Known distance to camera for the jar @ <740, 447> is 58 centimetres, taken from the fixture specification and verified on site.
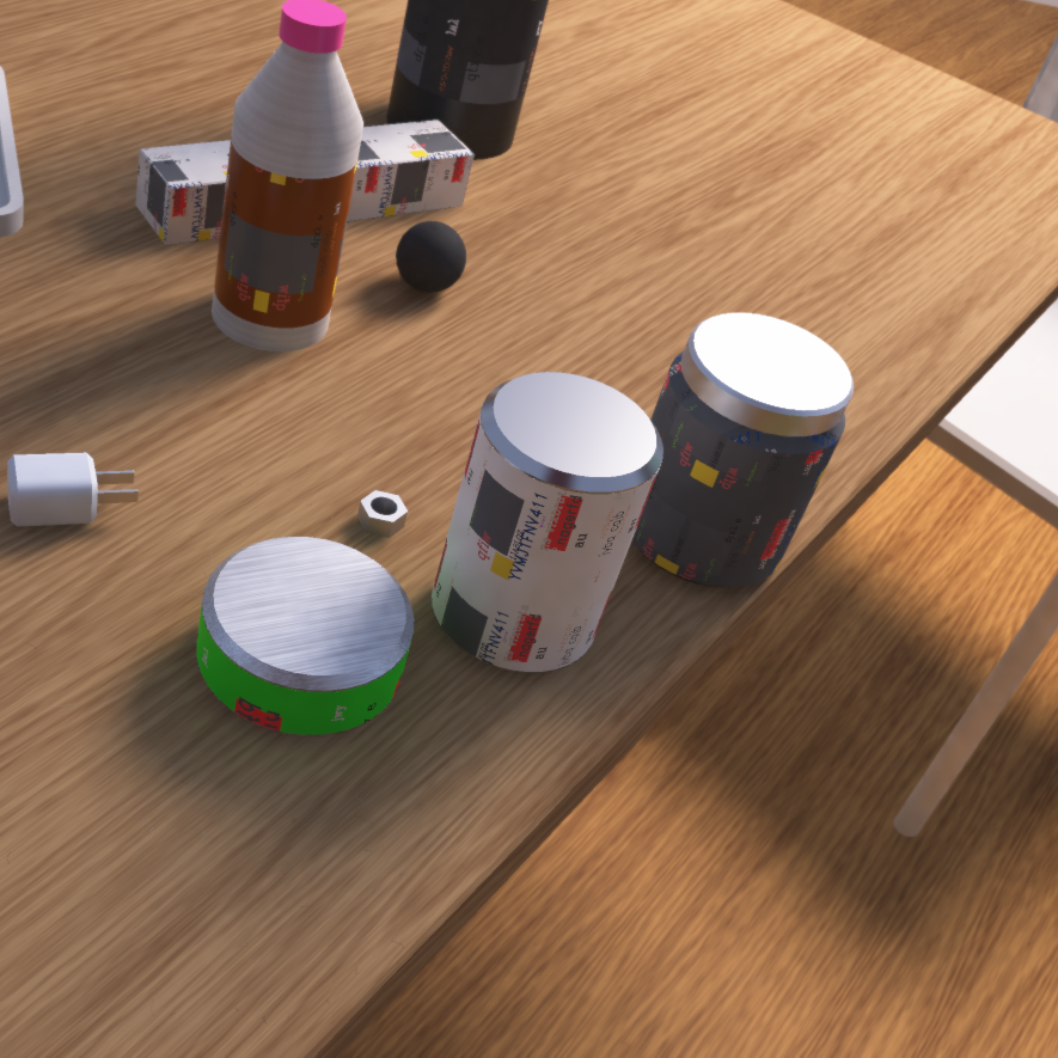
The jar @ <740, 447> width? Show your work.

Distance from the camera = 58.0 cm (as stated)
Edges: (654, 411), (814, 489)
Apparent size = sqrt((814 - 654)^2 + (489 - 411)^2) = 178 px
Focal length: about 1460 px
True size = distance from the camera * apparent size / focal length = 58.0 * 178 / 1460 = 7.1 cm
